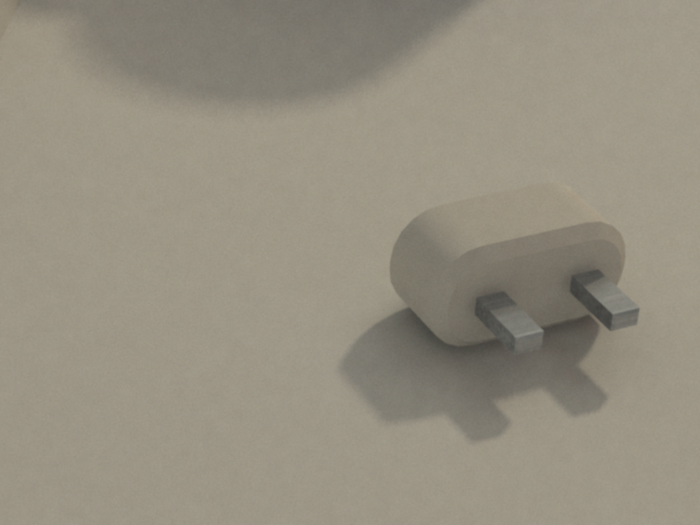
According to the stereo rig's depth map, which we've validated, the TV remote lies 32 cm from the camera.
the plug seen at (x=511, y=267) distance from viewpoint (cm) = 48
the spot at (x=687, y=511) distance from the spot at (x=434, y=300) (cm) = 7
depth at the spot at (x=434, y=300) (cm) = 47
